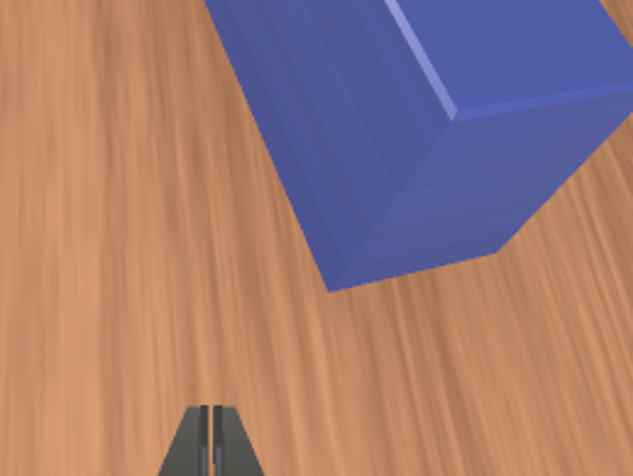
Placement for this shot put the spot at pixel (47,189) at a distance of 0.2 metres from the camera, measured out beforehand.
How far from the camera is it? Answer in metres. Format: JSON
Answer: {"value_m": 0.2}
